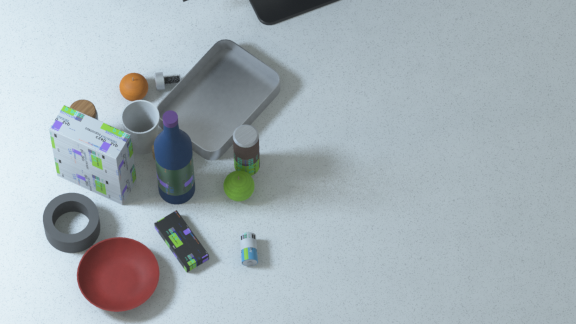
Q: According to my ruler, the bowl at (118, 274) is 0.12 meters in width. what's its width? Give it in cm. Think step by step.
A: Real size = 12.0 cm (your figure)
Answer: 12.0 cm
